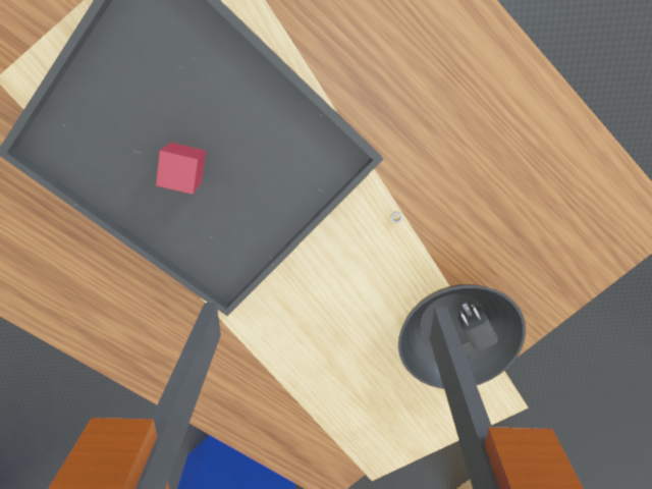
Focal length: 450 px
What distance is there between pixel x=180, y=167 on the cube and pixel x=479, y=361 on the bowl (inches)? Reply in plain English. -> roughly 13.9 inches
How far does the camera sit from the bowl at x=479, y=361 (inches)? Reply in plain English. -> The depth is 18.6 inches.
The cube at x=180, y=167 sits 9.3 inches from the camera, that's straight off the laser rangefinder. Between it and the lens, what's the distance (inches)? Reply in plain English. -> I'll go with the given 9.3 inches.
